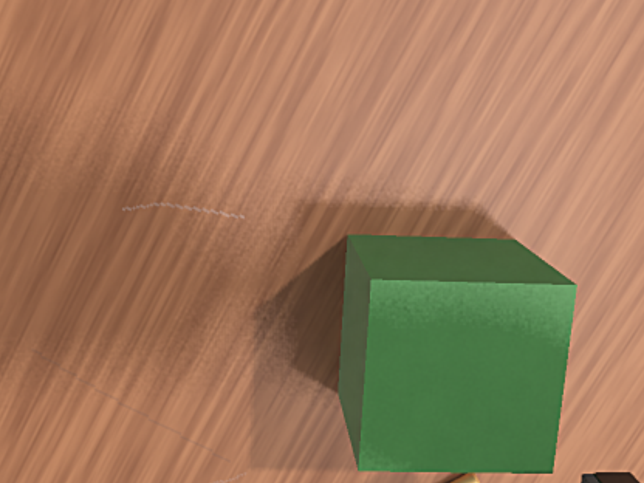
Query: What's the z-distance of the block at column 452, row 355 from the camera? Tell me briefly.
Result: It's about 15.4 centimeters away.
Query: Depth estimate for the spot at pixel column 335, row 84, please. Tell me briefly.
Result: It's 17.8 centimeters away.
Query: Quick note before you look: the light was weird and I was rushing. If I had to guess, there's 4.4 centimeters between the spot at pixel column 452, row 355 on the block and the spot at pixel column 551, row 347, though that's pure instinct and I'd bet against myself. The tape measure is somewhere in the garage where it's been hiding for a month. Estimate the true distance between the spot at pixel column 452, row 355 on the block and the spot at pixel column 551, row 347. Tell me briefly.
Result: 1.8 centimeters
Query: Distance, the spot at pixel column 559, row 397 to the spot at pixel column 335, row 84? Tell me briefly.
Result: 7.5 centimeters or so.
